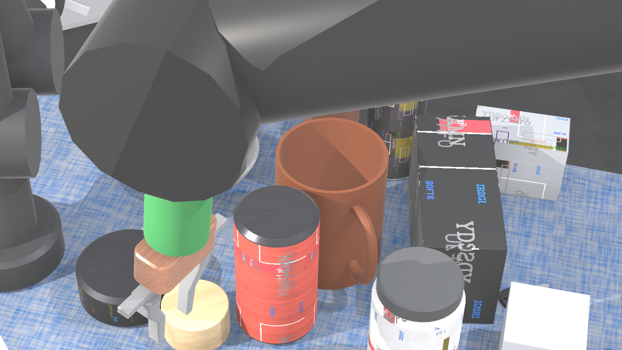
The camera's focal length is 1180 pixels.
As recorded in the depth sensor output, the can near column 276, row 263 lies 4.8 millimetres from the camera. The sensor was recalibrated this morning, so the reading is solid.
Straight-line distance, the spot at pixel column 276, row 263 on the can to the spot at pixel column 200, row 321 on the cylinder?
92 millimetres
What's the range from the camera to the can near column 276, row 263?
I think there's been a mix-up: it looks like 888 millimetres, not 4.8 millimetres.
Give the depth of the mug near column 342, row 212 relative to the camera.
941 millimetres
